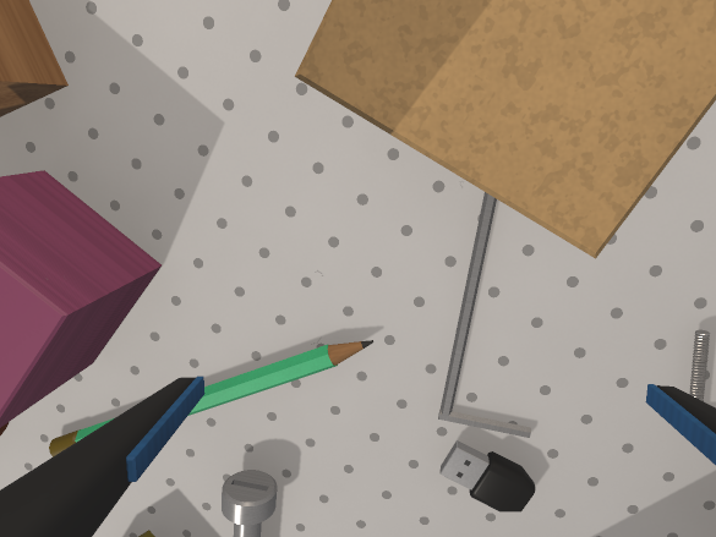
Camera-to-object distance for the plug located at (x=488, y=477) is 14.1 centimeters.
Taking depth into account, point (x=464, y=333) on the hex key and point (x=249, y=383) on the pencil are 5.8 centimeters apart.
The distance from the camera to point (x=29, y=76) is 12.7 centimeters.
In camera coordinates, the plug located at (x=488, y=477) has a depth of 14.1 centimeters.
